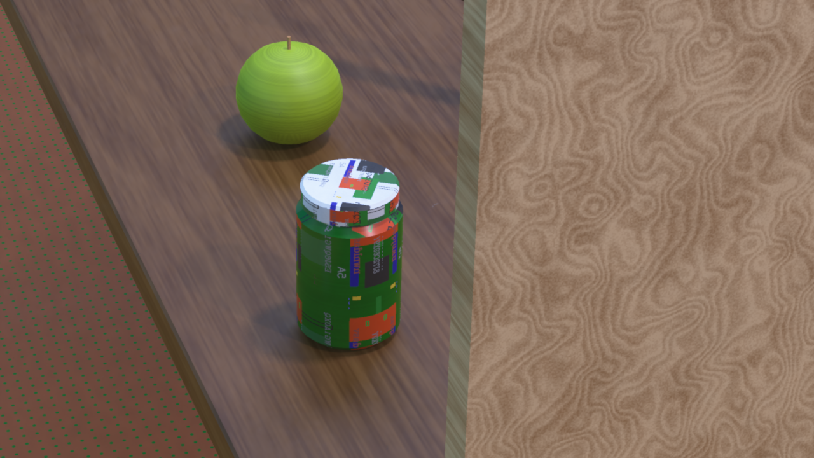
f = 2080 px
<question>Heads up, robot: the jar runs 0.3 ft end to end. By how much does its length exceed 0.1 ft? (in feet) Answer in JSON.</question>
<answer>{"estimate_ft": 0.2}</answer>
